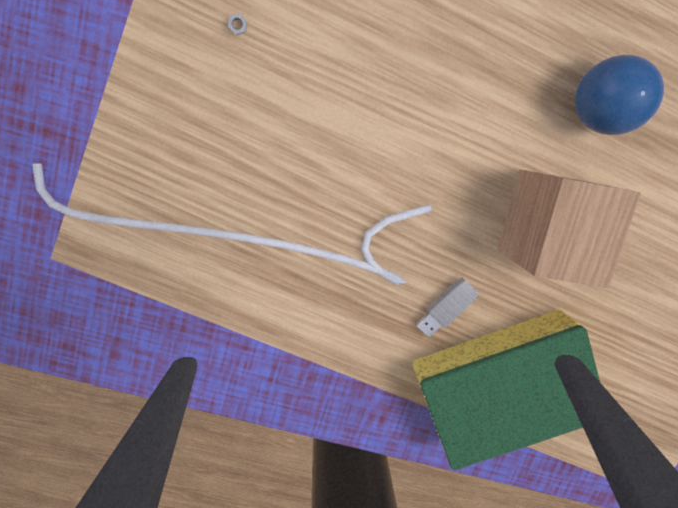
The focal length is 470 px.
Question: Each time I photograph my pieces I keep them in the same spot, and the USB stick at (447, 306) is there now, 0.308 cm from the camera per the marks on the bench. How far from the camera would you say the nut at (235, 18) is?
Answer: Roughly 0.263 m from the viewpoint.

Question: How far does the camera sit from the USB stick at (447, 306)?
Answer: 0.308 cm can't be right. It looks like about 0.308 m.

